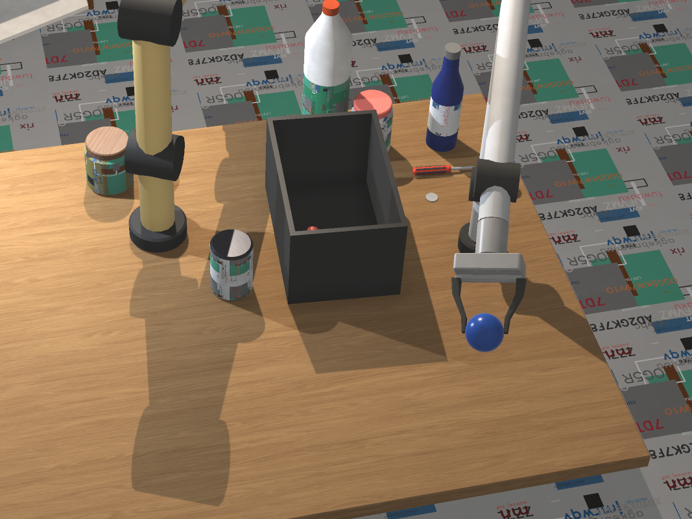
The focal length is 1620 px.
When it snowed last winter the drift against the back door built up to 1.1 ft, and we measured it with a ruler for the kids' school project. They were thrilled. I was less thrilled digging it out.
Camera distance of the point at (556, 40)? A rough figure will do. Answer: about 15 ft
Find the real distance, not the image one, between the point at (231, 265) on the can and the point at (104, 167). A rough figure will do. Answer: about 1 ft
